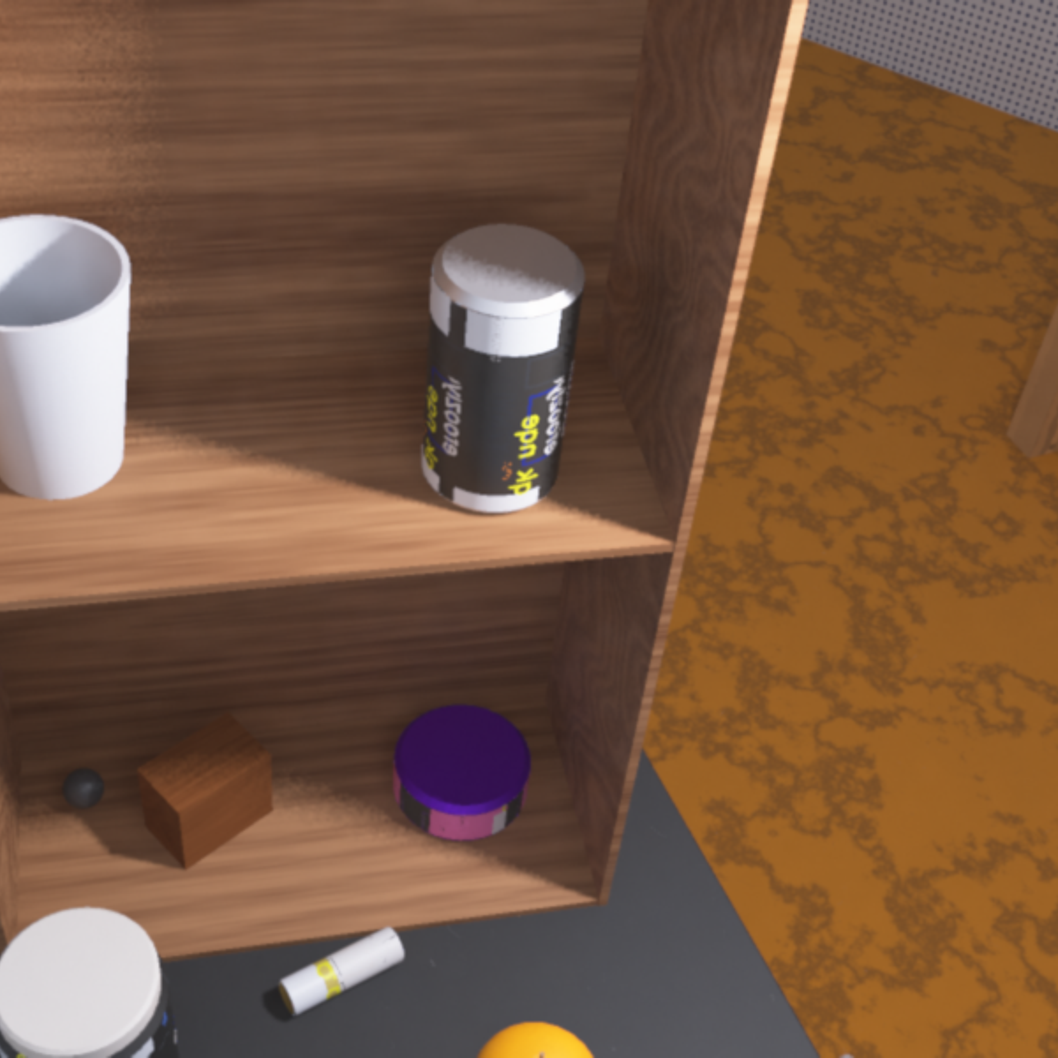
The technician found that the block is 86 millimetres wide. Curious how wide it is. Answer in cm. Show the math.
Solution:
Real span ≈ 8.6 cm, as given
No estimate is needed, so the answer is 8.6 cm.
